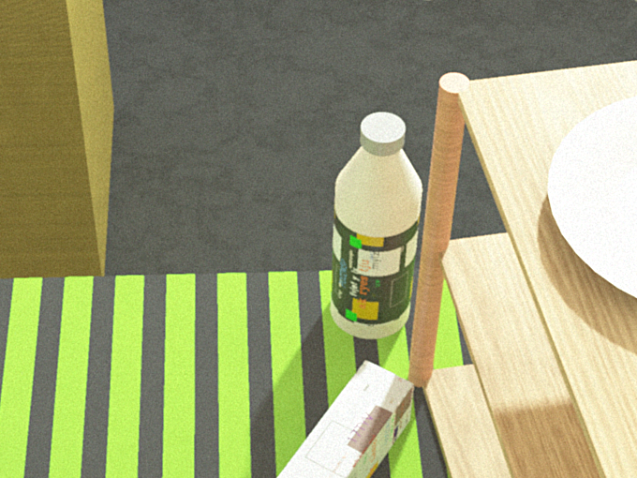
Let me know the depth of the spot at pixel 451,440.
107.7 cm
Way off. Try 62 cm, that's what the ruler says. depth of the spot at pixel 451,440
62 cm
